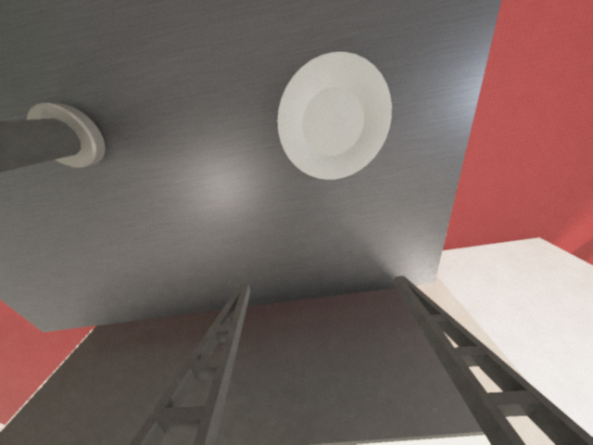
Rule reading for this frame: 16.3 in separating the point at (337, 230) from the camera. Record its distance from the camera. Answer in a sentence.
The point at (337, 230) has a depth from the camera of 16.3 in.
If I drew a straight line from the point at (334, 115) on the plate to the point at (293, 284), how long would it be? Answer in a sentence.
The Euclidean distance from the point at (334, 115) on the plate to the point at (293, 284) measures 14.4 in.
